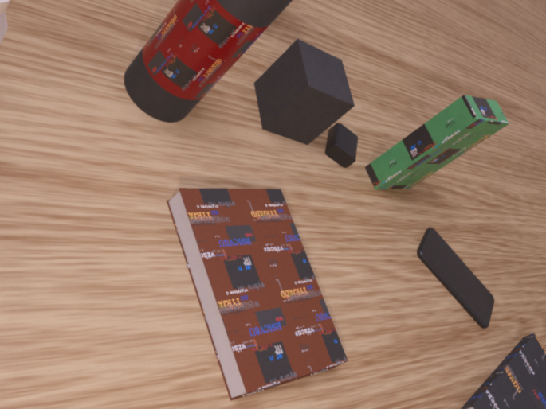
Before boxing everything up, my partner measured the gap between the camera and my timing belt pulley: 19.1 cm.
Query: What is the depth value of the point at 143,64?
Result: 58.8 cm
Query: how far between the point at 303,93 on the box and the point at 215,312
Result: 27.6 cm
